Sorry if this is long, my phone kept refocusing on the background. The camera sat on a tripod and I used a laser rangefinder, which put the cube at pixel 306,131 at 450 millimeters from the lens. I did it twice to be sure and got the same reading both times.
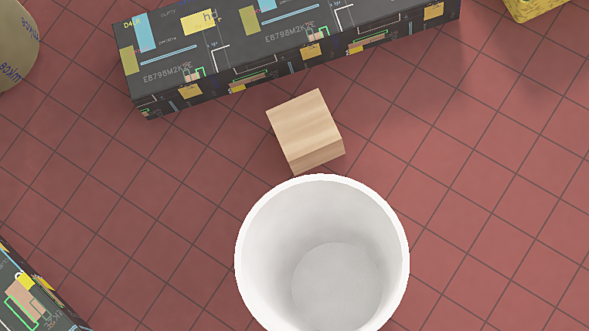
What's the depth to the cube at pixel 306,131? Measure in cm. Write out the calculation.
Depth ≈ 45.0 cm, as given
There's nothing to calculate: the depth is 45.0 cm.
